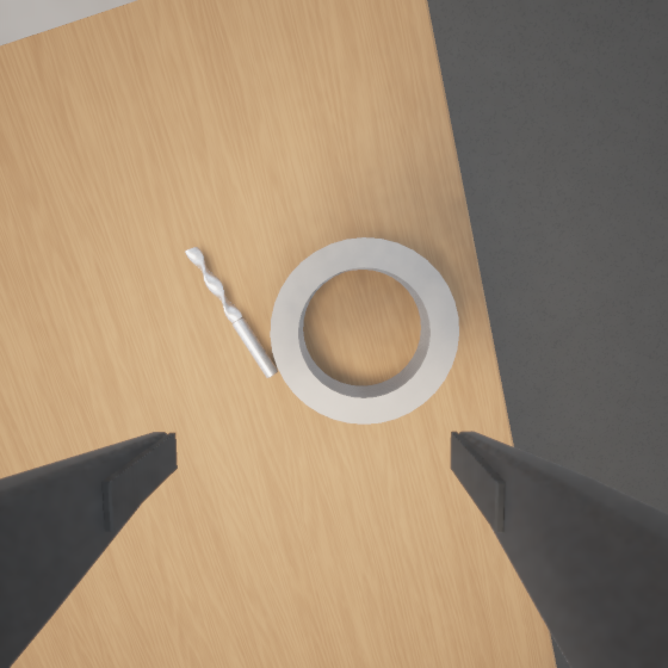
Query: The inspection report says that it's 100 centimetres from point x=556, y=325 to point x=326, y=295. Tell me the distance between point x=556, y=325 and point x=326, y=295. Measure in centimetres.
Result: 100 cm.
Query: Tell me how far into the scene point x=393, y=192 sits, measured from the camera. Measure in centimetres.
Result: 20.2 cm.
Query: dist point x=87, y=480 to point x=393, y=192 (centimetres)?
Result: 19.7 cm.
